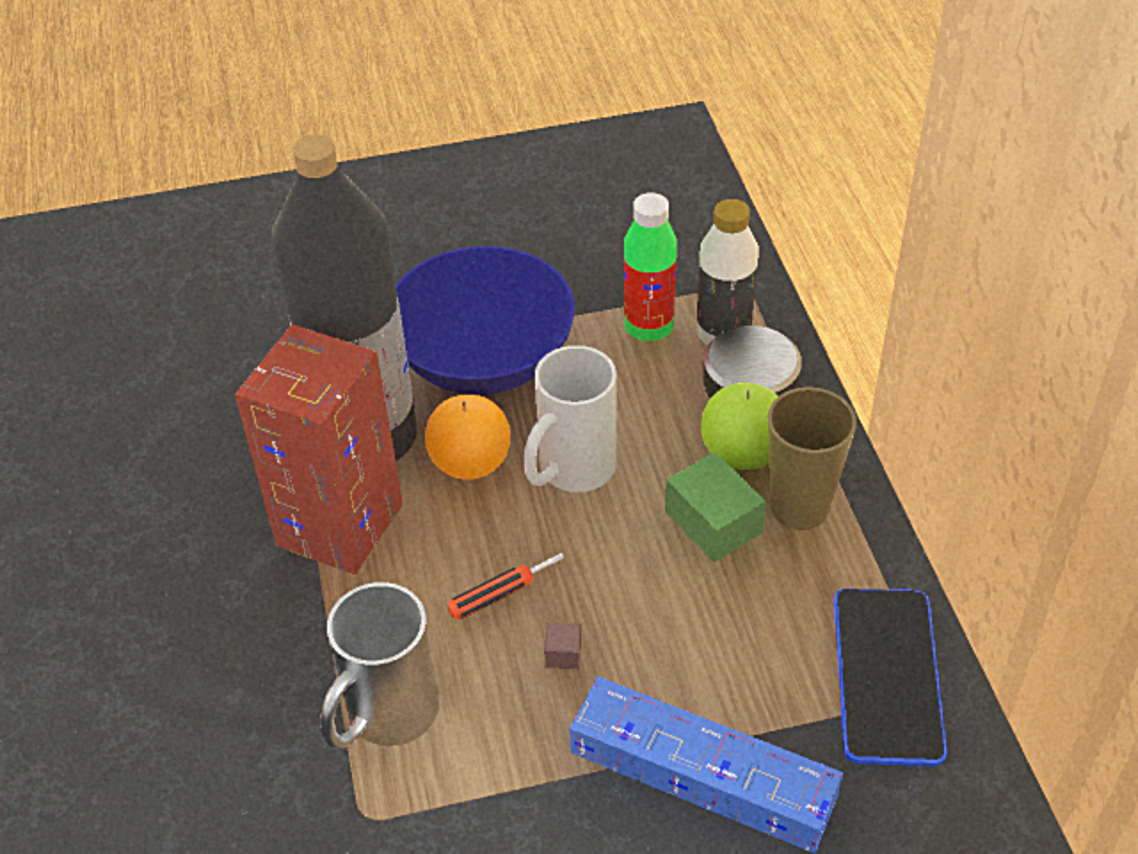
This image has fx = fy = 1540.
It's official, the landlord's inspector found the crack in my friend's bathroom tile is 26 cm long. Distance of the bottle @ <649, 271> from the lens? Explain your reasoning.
True span ≈ 4.4 cm
Edges: (625, 267), (674, 267)
Span in the image = 674 − 625 = 49 px
Distance from the camera = focal length × true span / span in the image = 1540 × 4.4 / 49 = 138.3 cm
